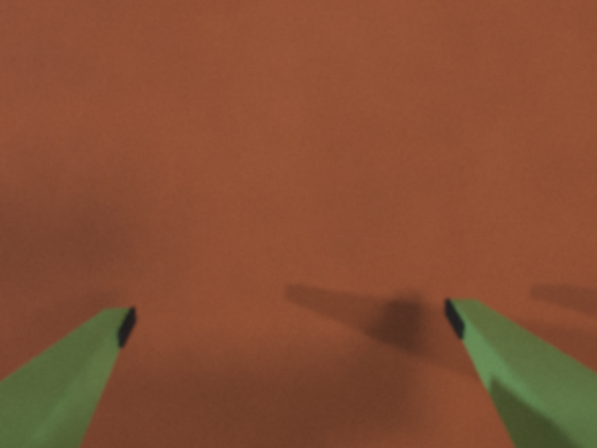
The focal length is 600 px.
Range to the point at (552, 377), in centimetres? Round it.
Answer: 12 cm.
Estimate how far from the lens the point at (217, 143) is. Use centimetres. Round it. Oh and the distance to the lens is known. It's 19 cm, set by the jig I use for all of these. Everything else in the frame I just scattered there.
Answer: 19 cm.
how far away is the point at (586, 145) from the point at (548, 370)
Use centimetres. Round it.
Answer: 8 cm.
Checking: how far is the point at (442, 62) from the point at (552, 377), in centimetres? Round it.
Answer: 9 cm.
